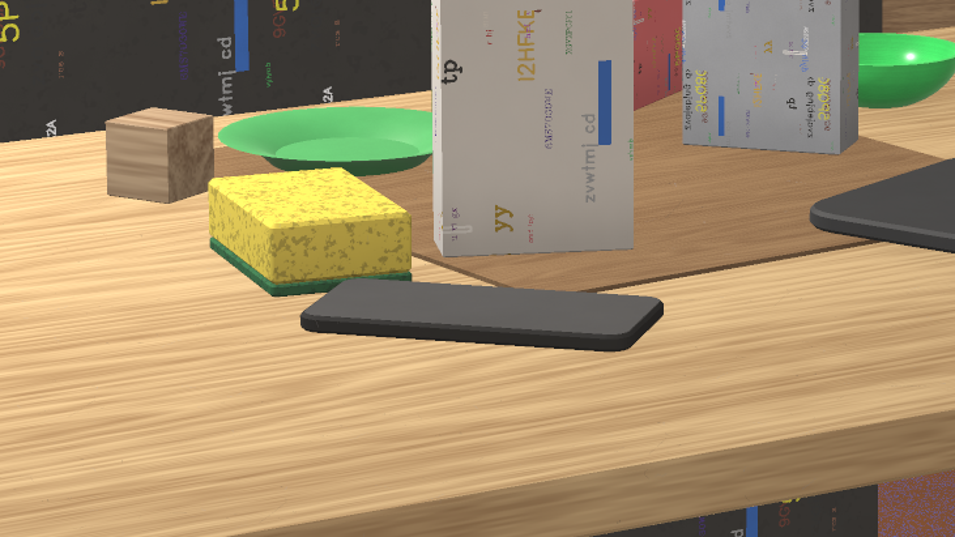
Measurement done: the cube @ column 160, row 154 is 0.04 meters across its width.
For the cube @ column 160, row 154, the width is 0.04 meters.
